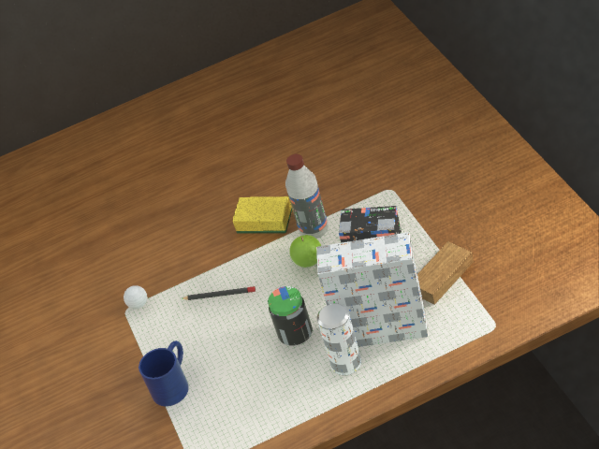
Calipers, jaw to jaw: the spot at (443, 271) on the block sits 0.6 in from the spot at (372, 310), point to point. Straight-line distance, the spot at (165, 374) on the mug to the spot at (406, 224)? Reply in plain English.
I get 1.8 ft.

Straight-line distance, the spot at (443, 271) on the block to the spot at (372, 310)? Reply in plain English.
Roughly 0.6 ft. The 0.6 in figure must have the wrong number or unit.

